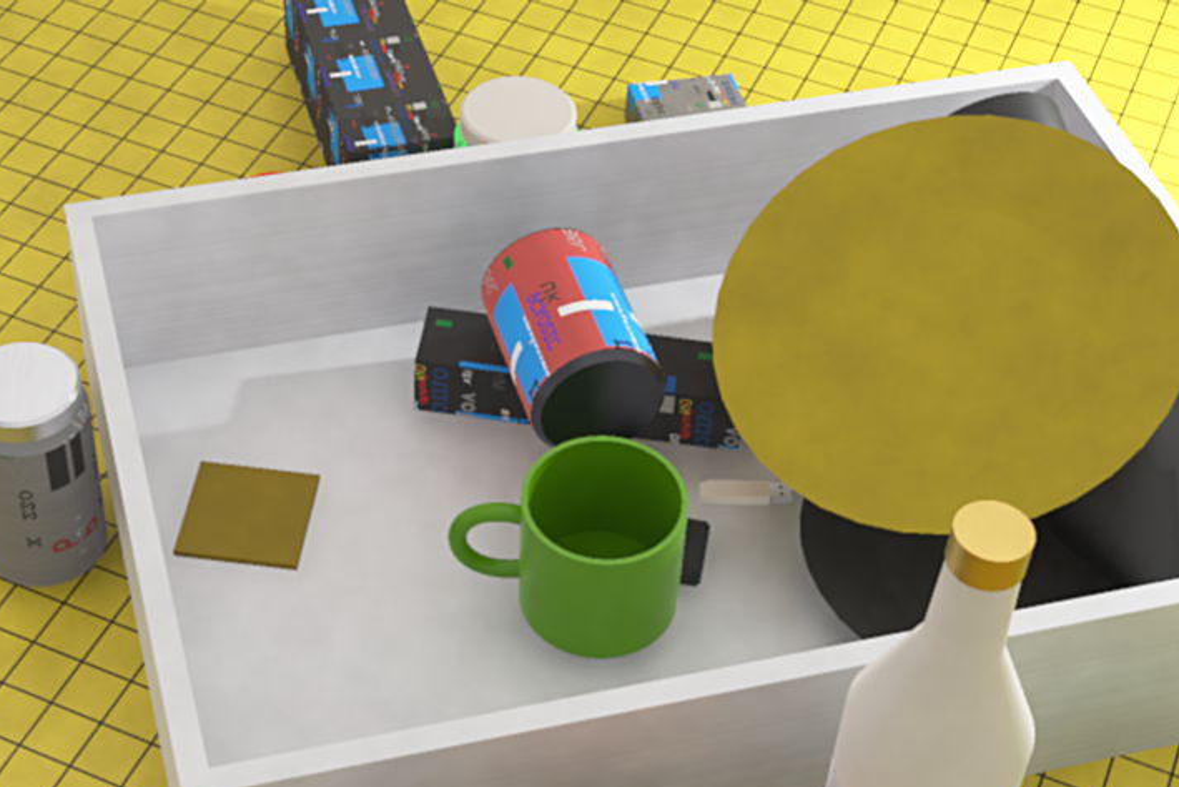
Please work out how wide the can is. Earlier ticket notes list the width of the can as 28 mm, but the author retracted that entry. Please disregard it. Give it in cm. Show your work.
Distance ≈ 117.0 cm
Edges: (509, 369), (632, 312)
Apparent span = √((632 − 509)² + (369 − 312)²) = 136 px
Focal length ≈ 2220 px
True span = distance × apparent span / focal length = 117.0 × 136 / 2220 = 7.2 cm
